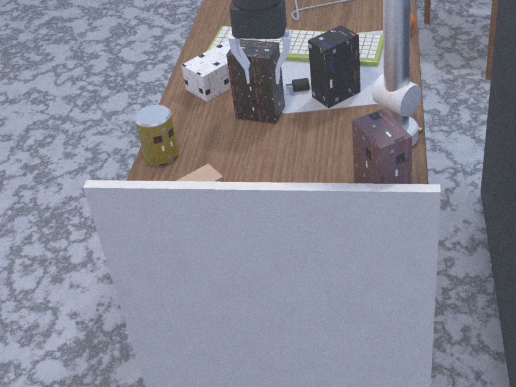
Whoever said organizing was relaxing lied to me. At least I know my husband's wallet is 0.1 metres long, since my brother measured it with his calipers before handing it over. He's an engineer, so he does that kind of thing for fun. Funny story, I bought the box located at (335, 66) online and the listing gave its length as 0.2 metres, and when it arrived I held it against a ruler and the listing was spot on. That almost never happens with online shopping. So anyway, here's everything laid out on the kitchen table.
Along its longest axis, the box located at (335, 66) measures 0.2 metres.
